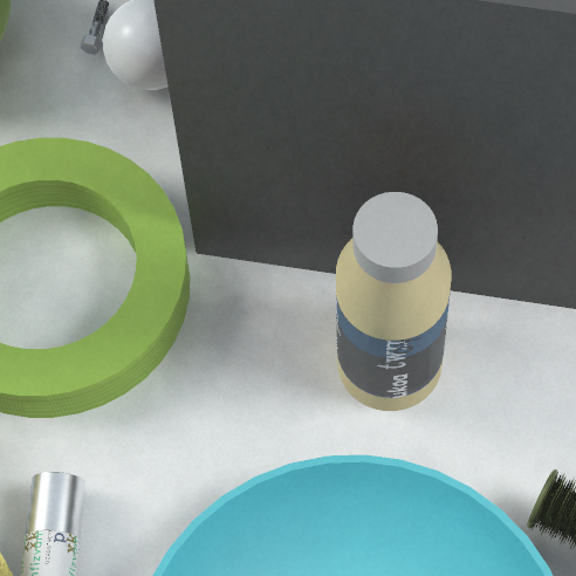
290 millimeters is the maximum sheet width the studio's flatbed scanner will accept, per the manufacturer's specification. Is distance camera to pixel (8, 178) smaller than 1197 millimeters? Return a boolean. true
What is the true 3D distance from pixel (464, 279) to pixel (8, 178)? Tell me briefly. The 3D distance between pixel (464, 279) and pixel (8, 178) comes to 192 millimeters.
